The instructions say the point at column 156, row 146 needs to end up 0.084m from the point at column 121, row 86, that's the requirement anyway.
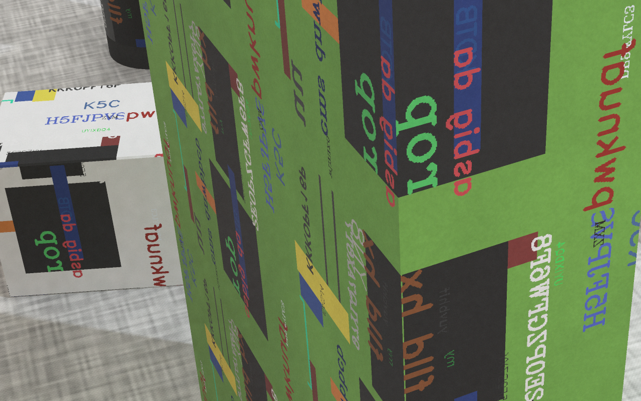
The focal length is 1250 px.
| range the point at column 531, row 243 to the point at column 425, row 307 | 0.026m. |
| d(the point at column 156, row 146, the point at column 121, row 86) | 0.06m. |
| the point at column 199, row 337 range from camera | 0.475m. |
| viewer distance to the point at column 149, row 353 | 0.543m. |
